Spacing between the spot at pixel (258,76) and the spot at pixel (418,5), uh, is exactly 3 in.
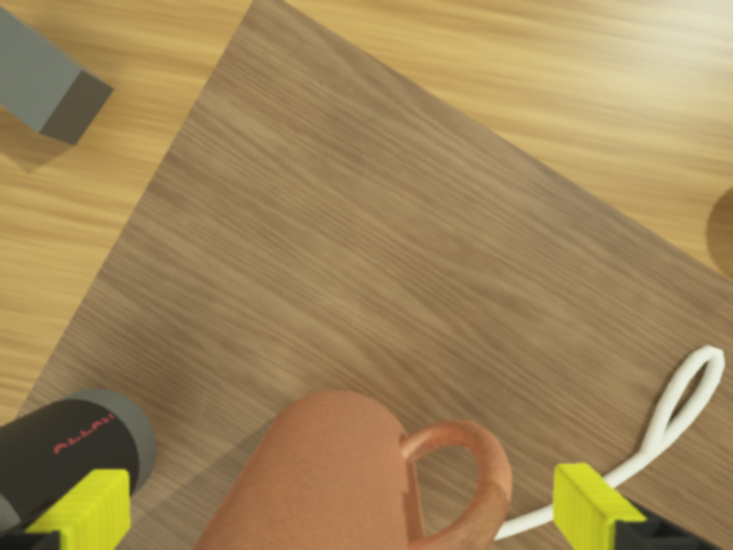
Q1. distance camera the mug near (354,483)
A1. The camera is 4.8 in from the mug near (354,483).

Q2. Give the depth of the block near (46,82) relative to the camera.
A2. The camera is 6.7 in from the block near (46,82).

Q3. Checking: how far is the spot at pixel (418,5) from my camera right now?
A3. Depth: 7.1 in.

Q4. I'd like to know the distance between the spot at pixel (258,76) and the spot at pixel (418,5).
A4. From what you told me, 3 in.

